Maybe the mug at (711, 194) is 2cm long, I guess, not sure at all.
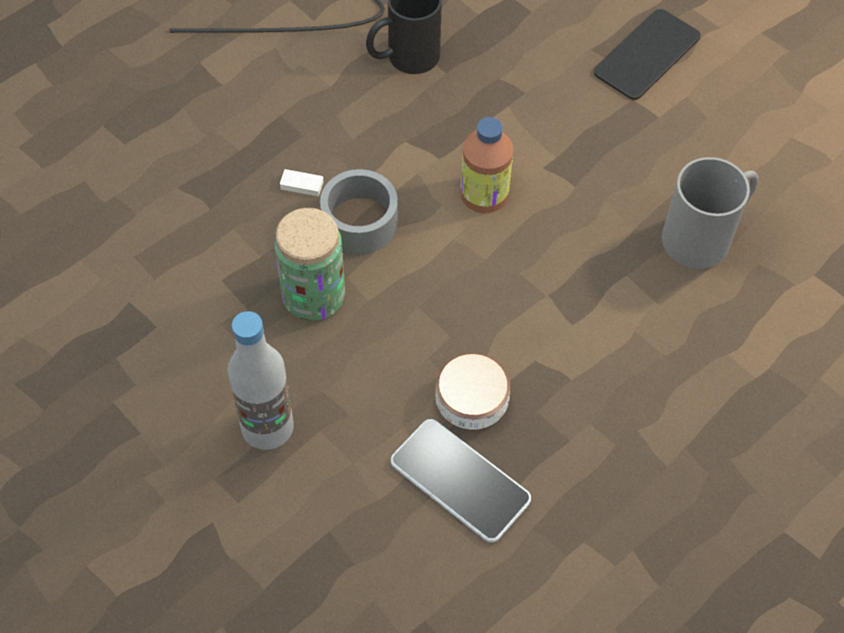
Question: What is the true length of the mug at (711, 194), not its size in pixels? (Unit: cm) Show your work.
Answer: Distance from the camera: about 165.7 cm
Opposite edges: (684, 264), (725, 160)
Size in pixels = sqrt((725 - 684)^2 + (264 - 160)^2) = 112 px
Focal length: about 1380 px
True size = distance from the camera * size in pixels / focal length = 165.7 * 112 / 1380 = 13.4 cm
